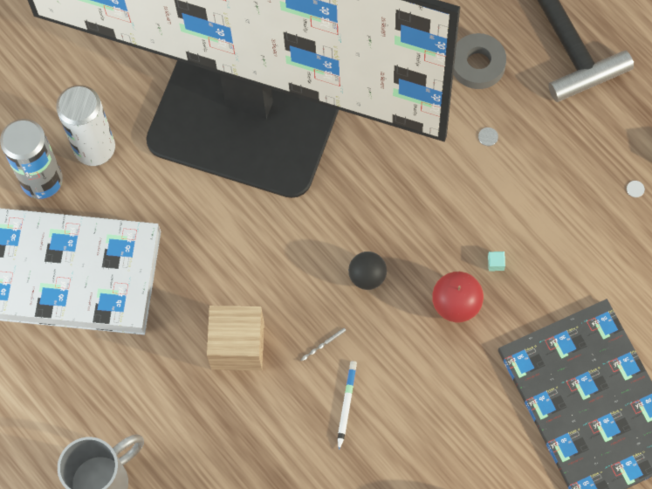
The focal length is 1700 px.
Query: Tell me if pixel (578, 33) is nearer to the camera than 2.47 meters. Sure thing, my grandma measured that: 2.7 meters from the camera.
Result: No.
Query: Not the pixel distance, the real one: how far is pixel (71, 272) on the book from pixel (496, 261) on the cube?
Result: Straight line: 0.63 meters.
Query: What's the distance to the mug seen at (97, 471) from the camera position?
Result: 2.47 meters.
